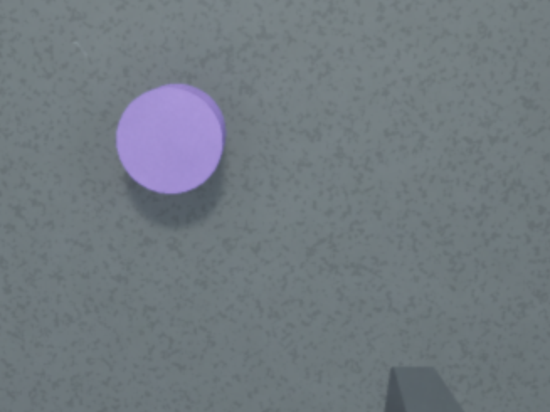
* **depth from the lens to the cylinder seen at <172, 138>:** 210 millimetres
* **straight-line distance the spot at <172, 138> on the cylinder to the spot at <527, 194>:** 117 millimetres
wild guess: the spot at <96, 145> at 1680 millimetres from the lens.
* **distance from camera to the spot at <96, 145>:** 231 millimetres
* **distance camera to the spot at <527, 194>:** 237 millimetres
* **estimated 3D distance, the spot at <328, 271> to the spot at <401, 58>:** 73 millimetres
